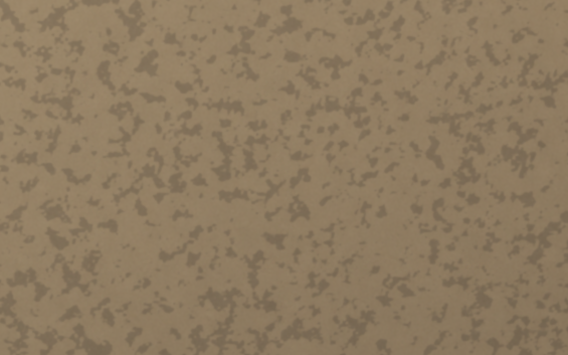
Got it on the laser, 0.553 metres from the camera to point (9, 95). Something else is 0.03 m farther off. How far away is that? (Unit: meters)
That would be 0.583 m.
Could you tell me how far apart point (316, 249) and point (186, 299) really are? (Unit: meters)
I get 0.031 m.
